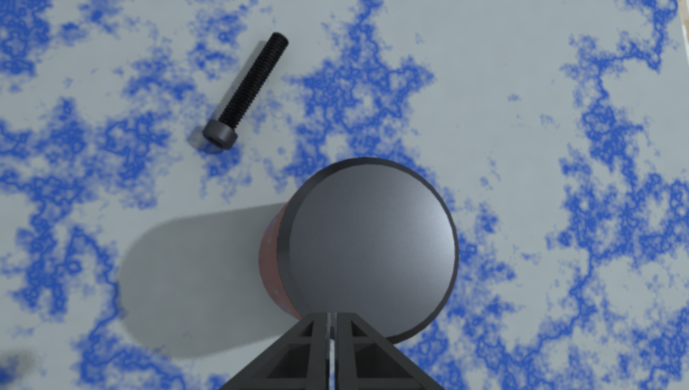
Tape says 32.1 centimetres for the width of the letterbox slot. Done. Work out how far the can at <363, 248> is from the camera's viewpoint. 18.1 centimetres from the camera.
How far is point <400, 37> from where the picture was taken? It's roughly 32.5 centimetres from the lens.
